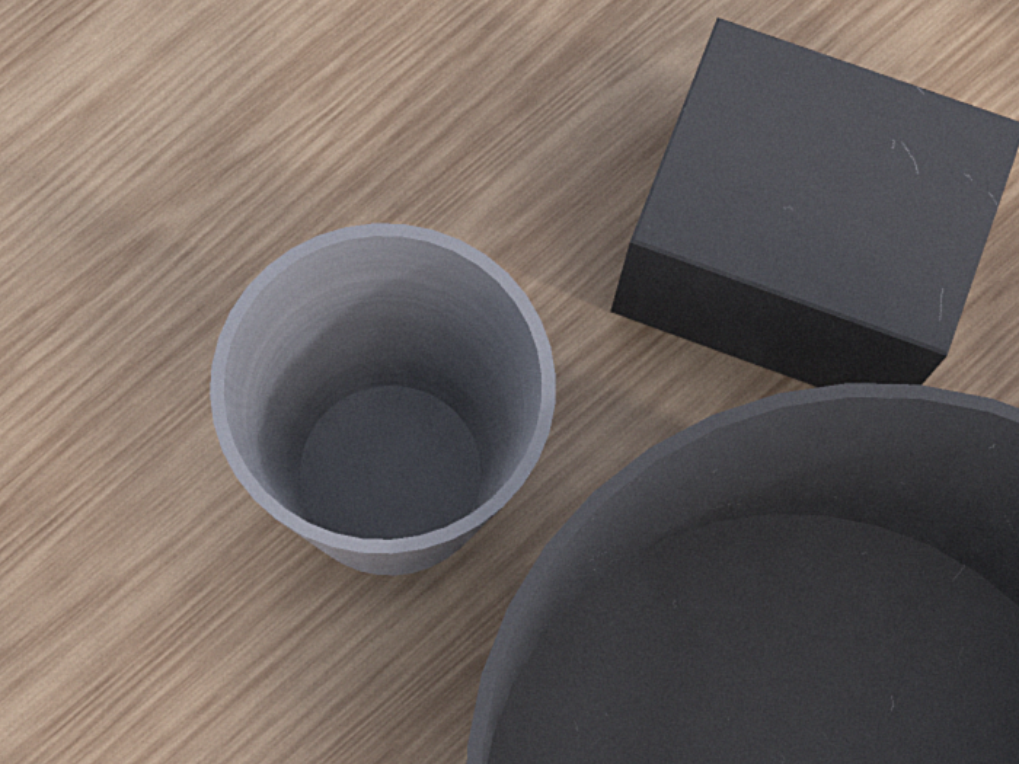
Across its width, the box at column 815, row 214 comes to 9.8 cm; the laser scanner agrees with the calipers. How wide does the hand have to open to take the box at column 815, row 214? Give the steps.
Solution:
True span ~ 9.8 cm (given)
So the width is 9.8 cm.
